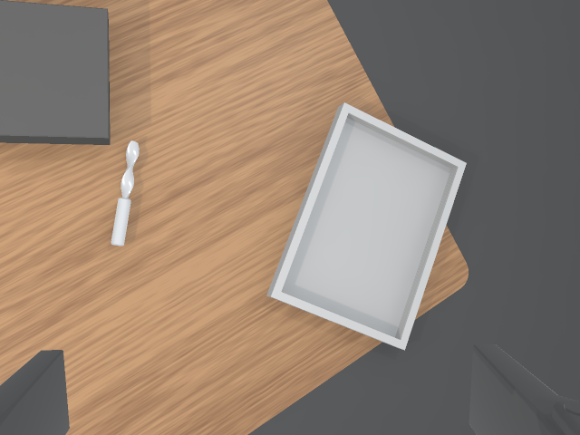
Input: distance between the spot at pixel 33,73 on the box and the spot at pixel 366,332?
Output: About 13in.
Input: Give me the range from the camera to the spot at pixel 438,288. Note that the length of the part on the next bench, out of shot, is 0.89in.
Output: About 19in.
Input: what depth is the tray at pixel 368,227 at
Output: About 18in.
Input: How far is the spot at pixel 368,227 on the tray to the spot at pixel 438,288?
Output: About 3in.
